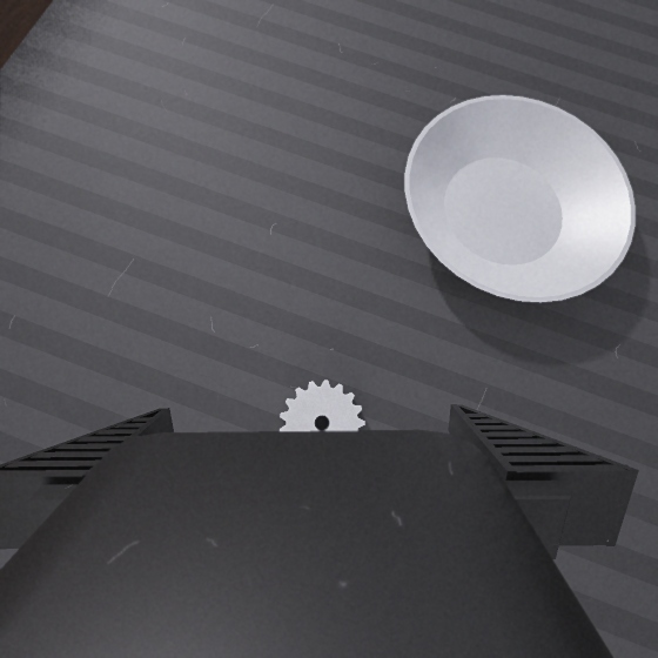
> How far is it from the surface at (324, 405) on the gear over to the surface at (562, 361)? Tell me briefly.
approx 15.1 cm
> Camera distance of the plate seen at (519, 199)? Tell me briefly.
24.6 cm, roughly.
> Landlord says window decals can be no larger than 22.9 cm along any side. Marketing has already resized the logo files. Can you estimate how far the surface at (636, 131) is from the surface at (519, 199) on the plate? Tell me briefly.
11.8 cm or so.
